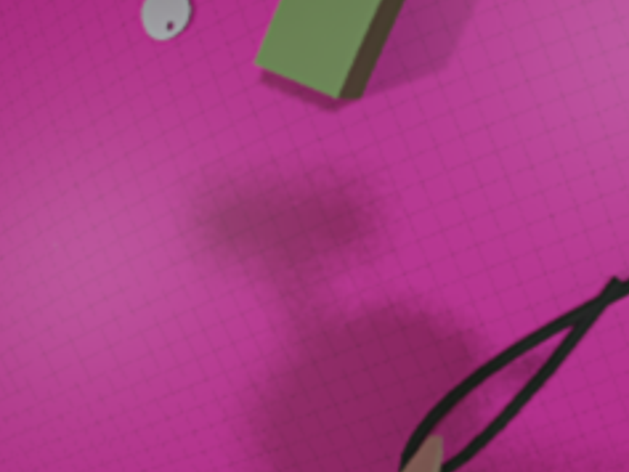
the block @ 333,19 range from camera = 0.24 m
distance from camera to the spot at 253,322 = 0.32 m
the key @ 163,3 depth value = 0.3 m
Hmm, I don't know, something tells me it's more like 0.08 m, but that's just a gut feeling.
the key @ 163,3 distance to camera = 0.3 m
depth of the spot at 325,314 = 0.31 m
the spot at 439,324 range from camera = 0.29 m
